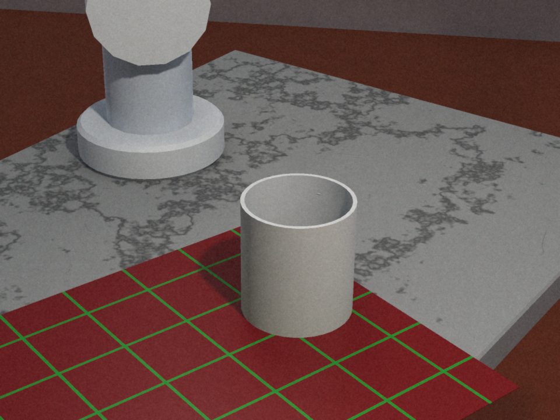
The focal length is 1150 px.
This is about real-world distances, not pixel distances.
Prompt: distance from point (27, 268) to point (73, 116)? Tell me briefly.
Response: approx 253.7 cm

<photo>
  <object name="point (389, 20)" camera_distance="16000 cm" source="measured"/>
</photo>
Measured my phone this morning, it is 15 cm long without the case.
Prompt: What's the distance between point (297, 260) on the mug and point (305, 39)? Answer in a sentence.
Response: I get 325 cm.

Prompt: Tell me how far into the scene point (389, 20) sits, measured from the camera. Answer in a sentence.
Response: That 16000 cm doesn't fit this picture. I'd estimate 405.8 cm.

